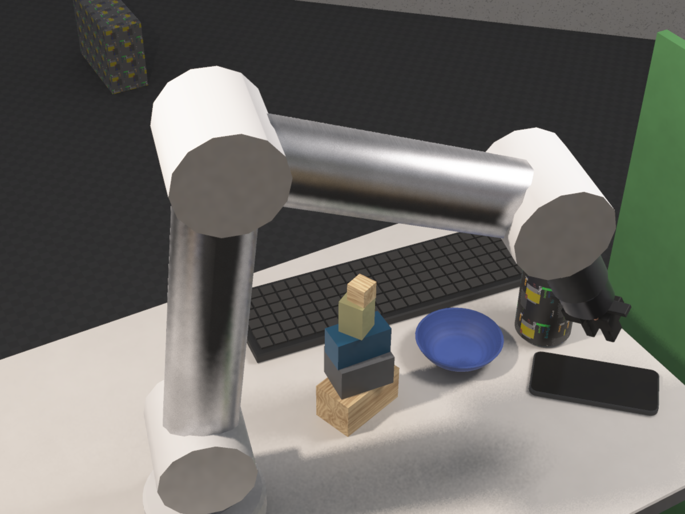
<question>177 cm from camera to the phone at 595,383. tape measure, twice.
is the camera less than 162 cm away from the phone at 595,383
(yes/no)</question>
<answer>no</answer>
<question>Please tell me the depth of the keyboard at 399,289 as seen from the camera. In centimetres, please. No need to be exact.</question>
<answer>193 cm</answer>
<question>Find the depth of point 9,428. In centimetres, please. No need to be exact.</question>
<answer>170 cm</answer>
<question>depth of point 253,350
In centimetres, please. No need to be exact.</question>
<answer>182 cm</answer>
